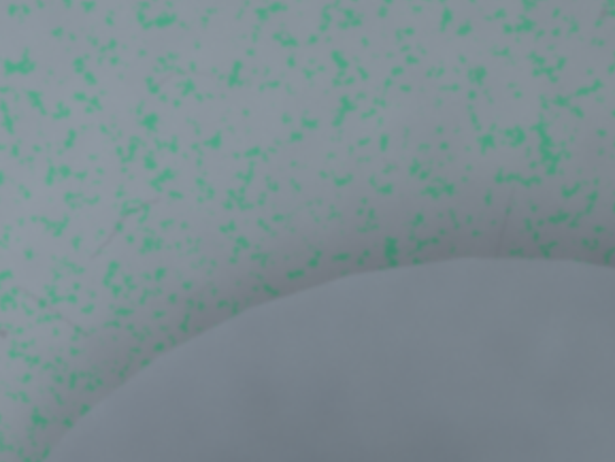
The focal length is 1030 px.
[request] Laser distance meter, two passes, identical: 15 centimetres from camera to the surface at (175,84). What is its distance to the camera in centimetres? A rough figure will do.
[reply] 15
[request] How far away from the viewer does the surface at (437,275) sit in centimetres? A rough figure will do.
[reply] 14
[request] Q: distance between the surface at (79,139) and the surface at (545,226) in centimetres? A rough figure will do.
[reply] 7
